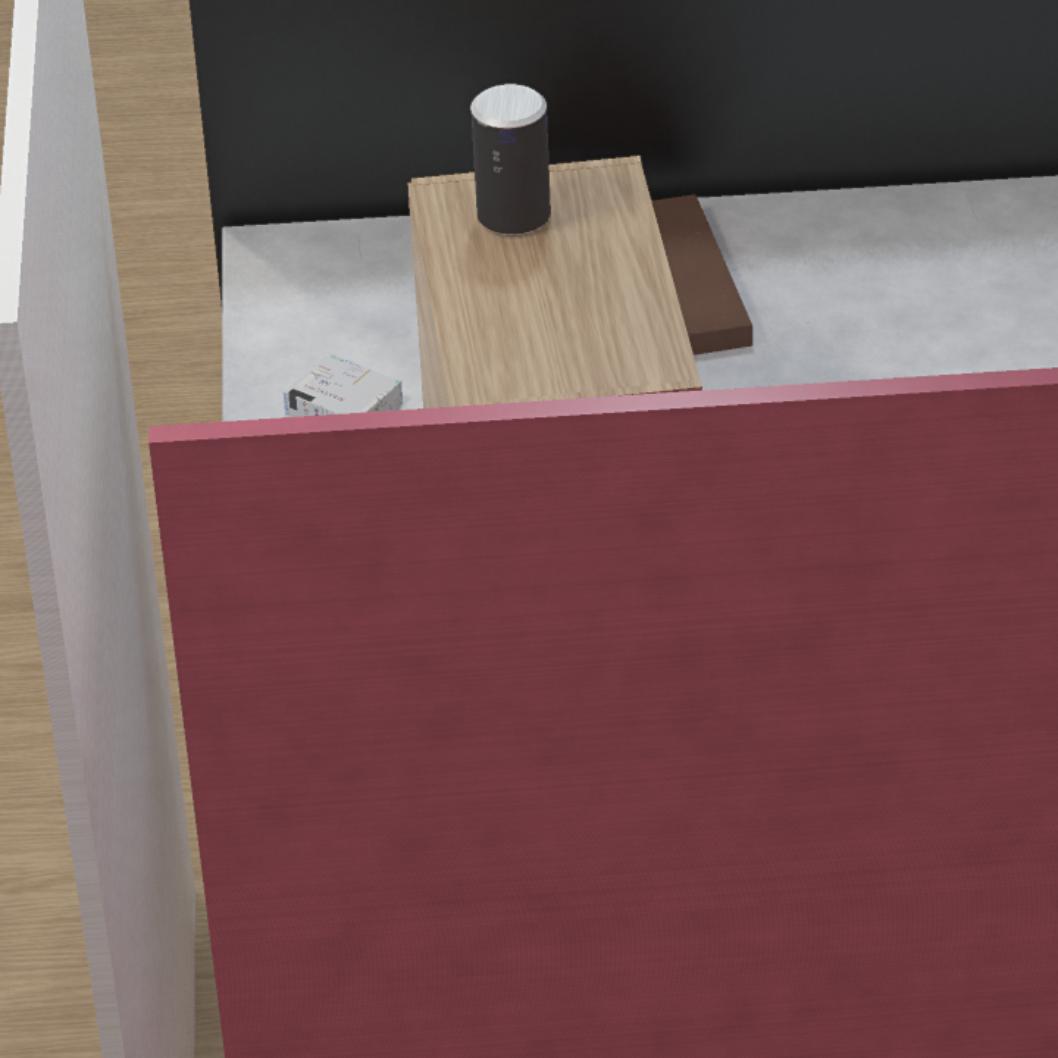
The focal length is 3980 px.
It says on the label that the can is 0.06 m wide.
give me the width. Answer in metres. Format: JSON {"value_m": 0.06}
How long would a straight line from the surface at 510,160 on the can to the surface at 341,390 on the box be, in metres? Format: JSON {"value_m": 0.39}
